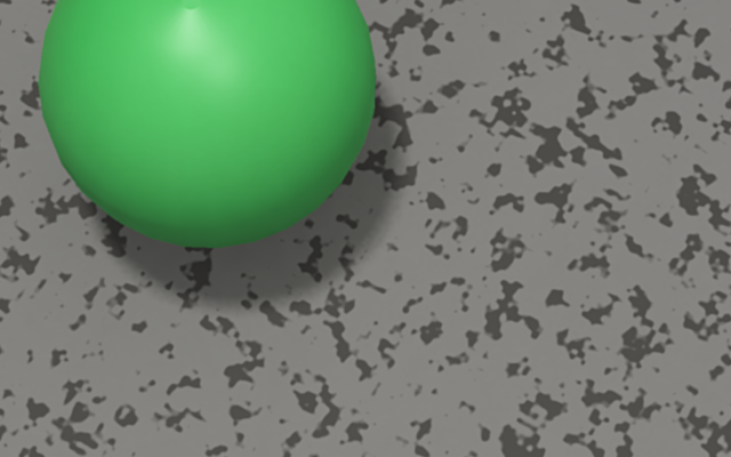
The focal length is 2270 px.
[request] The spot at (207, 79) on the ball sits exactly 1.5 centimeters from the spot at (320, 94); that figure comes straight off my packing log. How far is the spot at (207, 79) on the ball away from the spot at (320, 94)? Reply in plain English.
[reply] 1.5 centimeters, as you mentioned.
